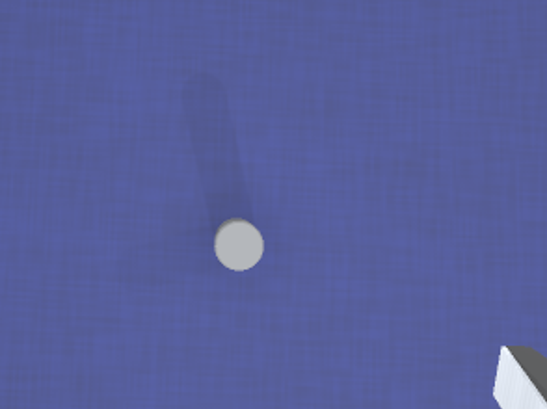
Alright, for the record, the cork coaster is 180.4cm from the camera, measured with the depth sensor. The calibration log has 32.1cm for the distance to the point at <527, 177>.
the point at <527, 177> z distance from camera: 32.1cm
